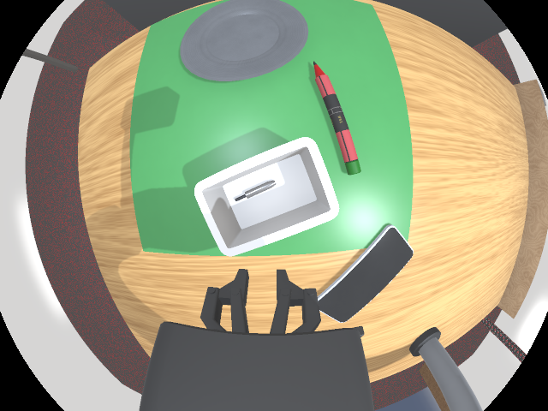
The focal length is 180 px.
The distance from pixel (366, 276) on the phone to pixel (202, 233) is 22 cm.
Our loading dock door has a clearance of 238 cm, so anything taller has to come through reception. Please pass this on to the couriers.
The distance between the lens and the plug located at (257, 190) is 19 cm.
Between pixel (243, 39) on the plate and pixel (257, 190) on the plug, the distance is 20 cm.
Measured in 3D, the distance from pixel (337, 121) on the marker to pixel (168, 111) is 21 cm.
